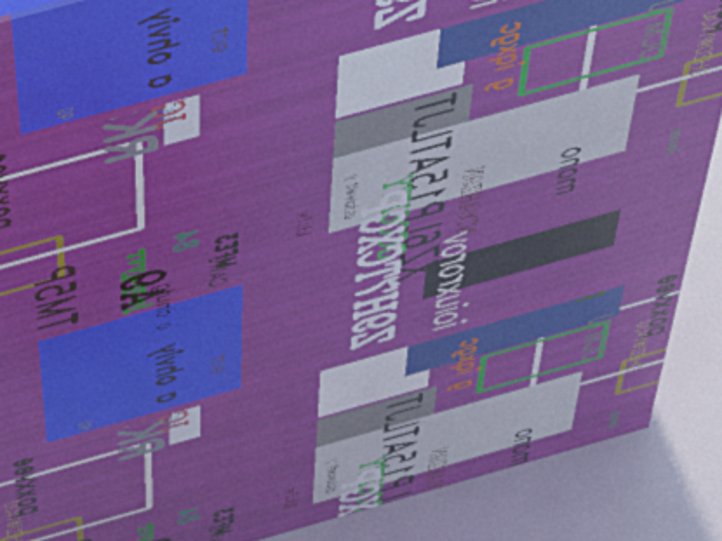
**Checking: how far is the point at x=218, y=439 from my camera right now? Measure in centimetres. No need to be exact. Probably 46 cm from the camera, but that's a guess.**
99

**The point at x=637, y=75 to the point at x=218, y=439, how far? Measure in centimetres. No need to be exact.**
15

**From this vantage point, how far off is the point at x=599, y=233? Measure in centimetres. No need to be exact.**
95

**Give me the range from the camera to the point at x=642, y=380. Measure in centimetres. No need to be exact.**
104

